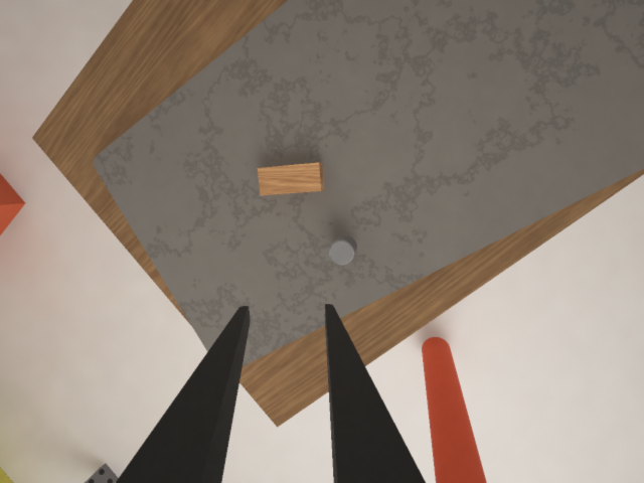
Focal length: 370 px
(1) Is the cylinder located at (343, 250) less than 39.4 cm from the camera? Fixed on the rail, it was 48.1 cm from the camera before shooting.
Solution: no
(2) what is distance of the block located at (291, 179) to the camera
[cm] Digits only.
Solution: 49.8
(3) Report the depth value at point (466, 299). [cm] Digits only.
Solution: 127.4
